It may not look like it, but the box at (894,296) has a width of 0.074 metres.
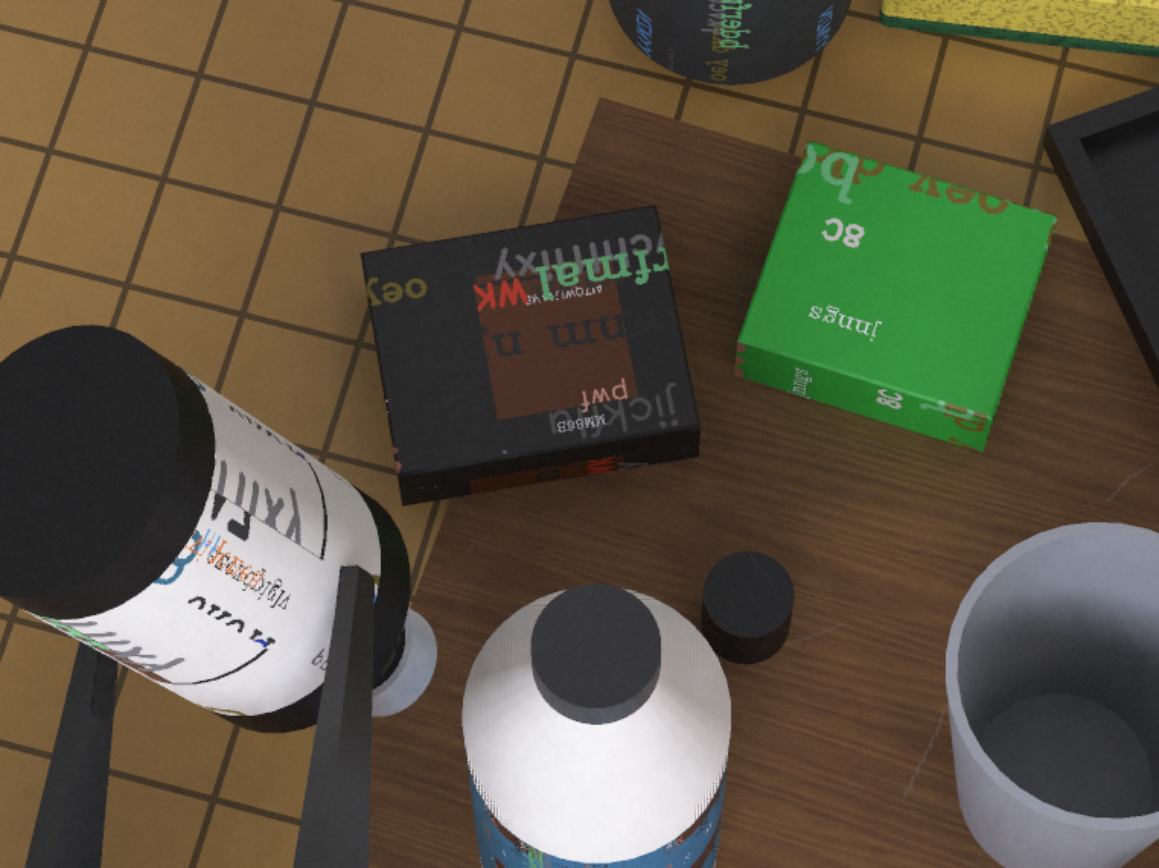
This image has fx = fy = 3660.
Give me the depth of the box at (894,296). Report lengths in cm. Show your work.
Actual span = 7.4 cm, as given
Opposite edges: (768, 255), (1020, 334)
Apparent span = √((1020 - 768)² + (334 - 255)²) = 264 px
Depth = focal length × actual span / apparent span = 3660 × 7.4 / 264 = 102.6 cm
